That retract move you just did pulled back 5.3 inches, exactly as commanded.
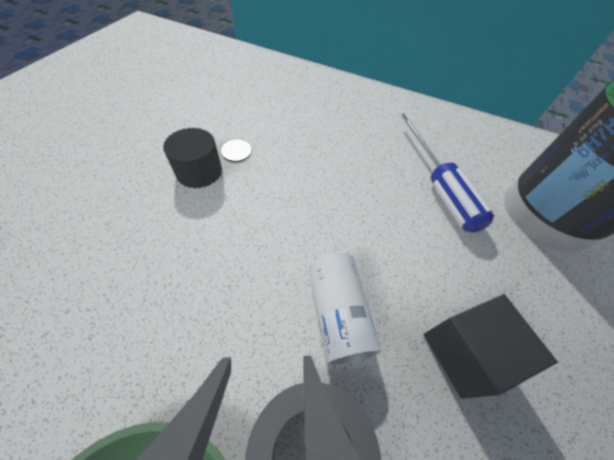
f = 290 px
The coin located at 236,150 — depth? Its depth is about 8.7 inches.
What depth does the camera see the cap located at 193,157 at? About 7.2 inches.
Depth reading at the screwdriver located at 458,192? 7.4 inches from the camera.
